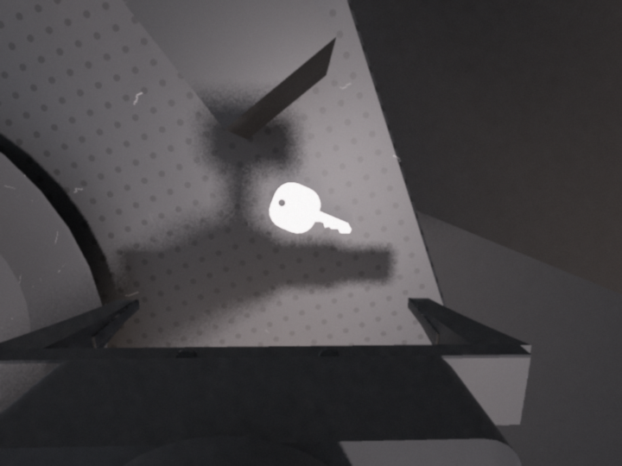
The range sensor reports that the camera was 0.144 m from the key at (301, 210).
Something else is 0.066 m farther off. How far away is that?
0.21 m.

